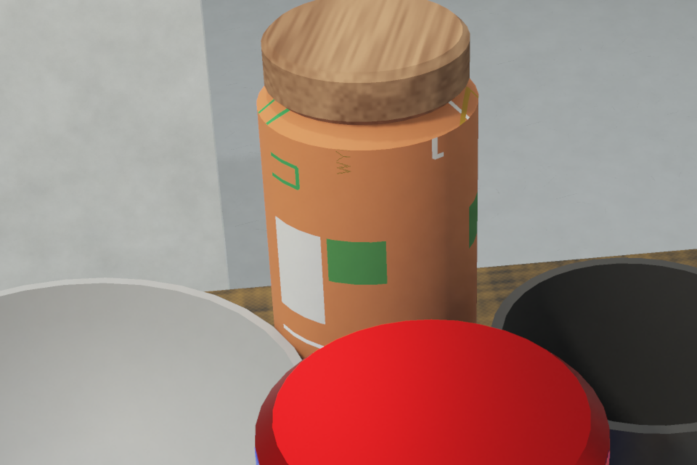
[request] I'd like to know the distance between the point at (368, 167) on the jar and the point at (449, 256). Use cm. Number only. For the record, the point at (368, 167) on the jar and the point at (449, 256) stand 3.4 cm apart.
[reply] 3.4
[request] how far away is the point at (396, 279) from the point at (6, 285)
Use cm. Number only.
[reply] 112.7
